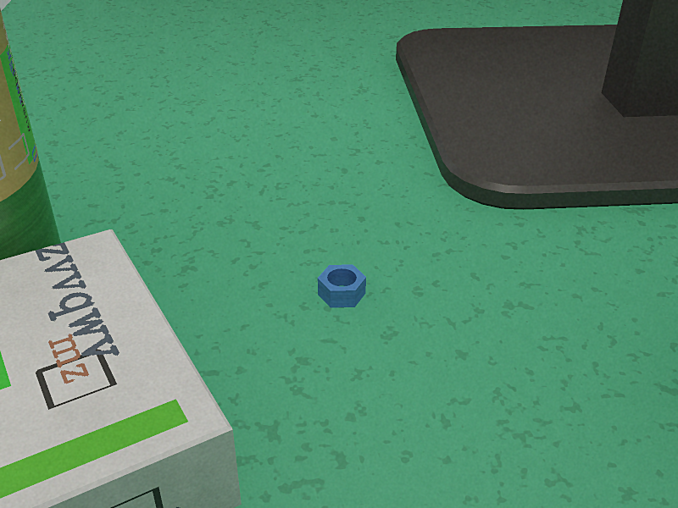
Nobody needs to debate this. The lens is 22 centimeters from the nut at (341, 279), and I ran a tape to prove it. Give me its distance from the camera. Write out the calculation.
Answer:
Depth = 22.0 cm (your figure)
There's nothing to calculate: the depth is 22.0 cm.
